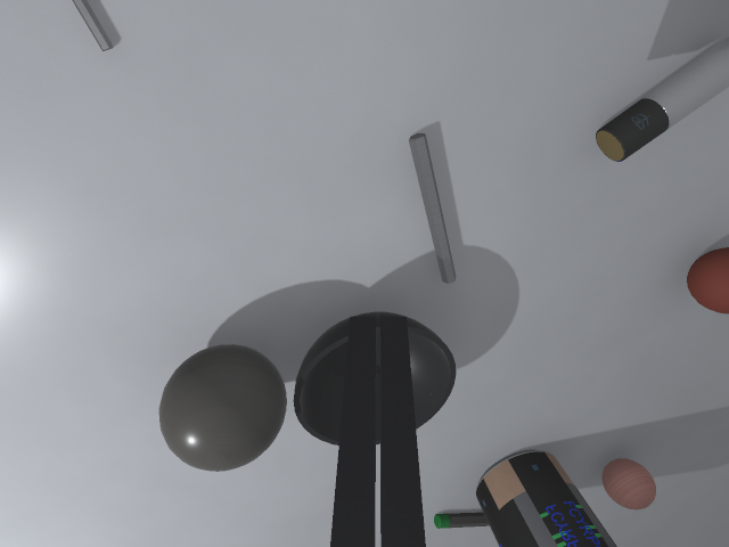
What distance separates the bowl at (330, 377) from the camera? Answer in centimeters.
Roughly 22.8 cm from the viewpoint.

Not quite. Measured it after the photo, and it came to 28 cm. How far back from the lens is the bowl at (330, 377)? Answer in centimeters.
The depth is 28 cm.

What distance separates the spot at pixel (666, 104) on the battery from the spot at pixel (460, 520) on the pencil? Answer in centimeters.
I get 41.3 cm.

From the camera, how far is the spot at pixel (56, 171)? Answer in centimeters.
The camera is 18.6 cm from the spot at pixel (56, 171).

